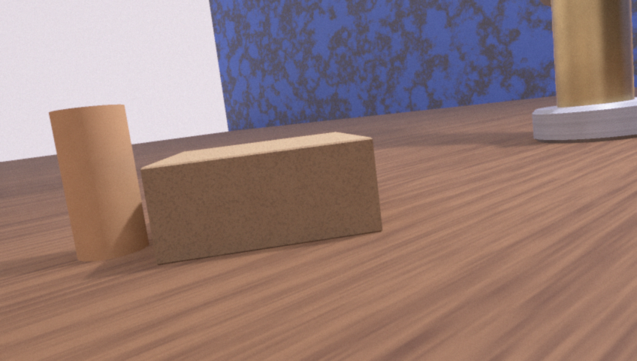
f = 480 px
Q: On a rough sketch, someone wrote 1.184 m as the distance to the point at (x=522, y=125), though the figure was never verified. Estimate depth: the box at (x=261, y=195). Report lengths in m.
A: 0.225 m
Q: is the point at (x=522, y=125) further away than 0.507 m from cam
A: Yes
